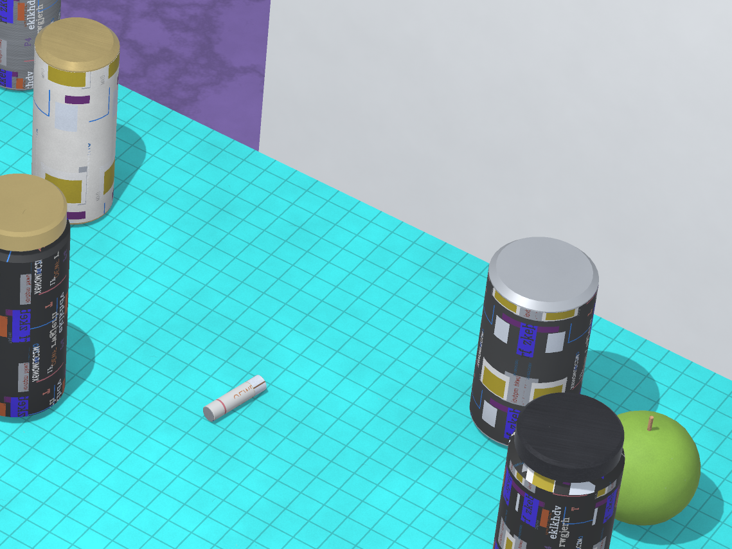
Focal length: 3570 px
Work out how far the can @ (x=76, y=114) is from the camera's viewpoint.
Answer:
7.3 feet
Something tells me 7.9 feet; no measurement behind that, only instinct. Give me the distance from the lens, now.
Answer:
7.3 feet
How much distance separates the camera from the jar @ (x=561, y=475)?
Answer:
6.5 feet
